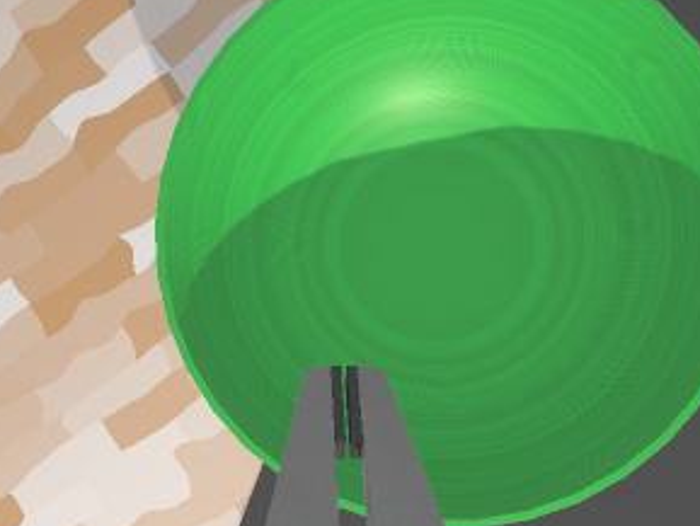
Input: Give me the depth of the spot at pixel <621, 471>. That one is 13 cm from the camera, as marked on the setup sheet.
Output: 13 cm
